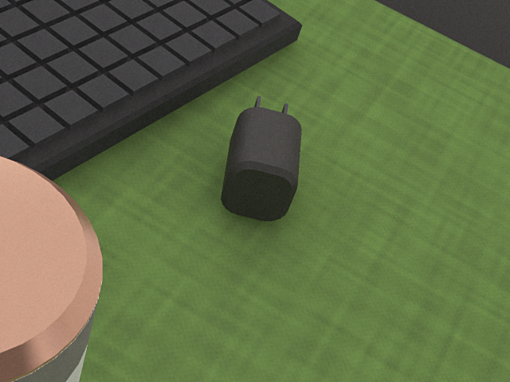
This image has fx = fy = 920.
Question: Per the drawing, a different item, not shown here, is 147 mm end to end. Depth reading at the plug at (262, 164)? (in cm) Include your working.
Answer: Actual span ≈ 4.7 cm
Endpoints: (254, 218), (272, 110)
Apparent span = √((272 − 254)² + (218 − 110)²) = 109 px
Depth = focal length × actual span ÷ apparent span = 920 × 4.7 ÷ 109 = 39.7 cm
